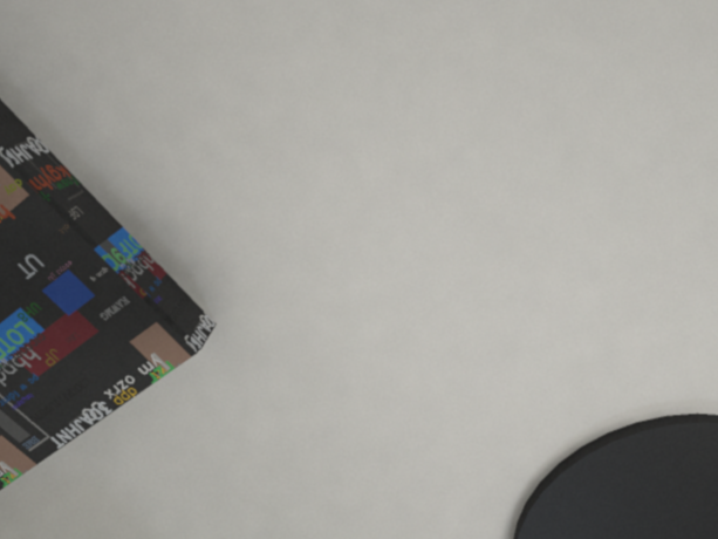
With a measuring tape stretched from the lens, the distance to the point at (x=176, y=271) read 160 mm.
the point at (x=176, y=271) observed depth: 160 mm
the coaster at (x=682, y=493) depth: 172 mm
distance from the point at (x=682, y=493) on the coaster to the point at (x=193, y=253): 155 mm
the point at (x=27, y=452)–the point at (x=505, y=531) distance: 139 mm
